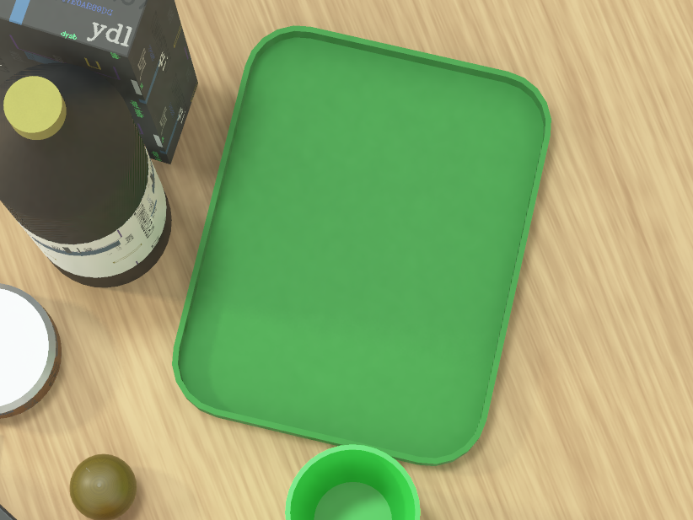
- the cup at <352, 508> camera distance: 1.33 meters
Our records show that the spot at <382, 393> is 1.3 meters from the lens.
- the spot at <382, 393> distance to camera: 1.3 meters
